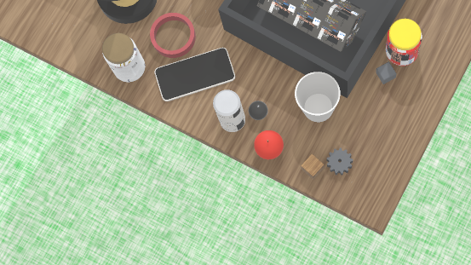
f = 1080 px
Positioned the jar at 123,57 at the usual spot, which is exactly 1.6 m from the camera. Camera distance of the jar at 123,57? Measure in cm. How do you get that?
Distance = 160.0 cm (given)
There's nothing to calculate: the depth is 160.0 cm.
